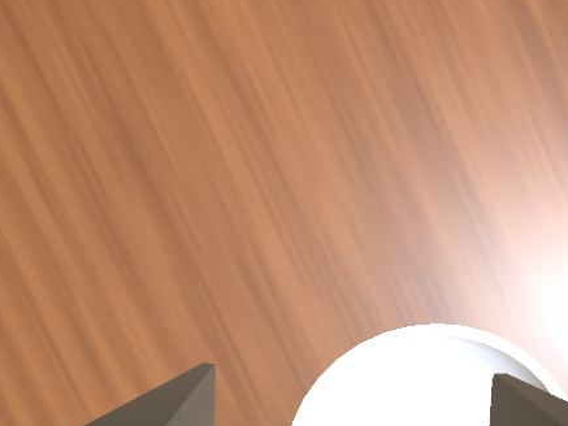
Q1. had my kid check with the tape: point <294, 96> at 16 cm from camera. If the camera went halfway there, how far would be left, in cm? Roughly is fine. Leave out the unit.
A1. 8

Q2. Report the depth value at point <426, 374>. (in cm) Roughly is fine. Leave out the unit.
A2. 16

